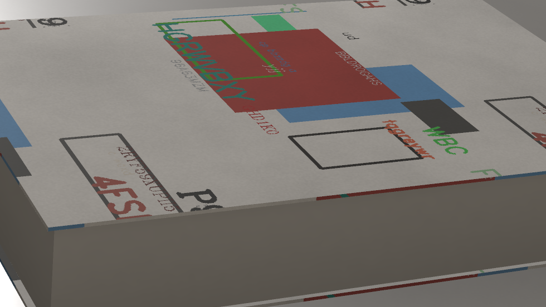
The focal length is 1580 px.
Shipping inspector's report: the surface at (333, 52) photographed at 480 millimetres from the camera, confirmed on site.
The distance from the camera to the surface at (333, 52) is 480 millimetres.
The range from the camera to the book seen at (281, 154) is 410 millimetres.
